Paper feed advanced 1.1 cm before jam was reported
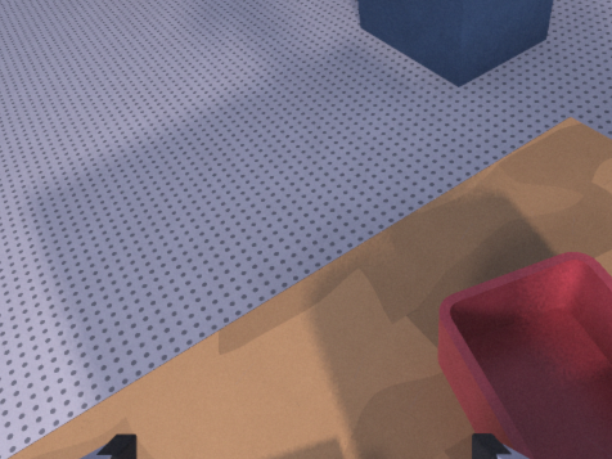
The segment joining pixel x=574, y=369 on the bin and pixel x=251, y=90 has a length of 166.6 cm.
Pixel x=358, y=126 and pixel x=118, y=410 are 137.2 cm apart.
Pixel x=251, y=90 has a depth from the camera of 184.1 cm.
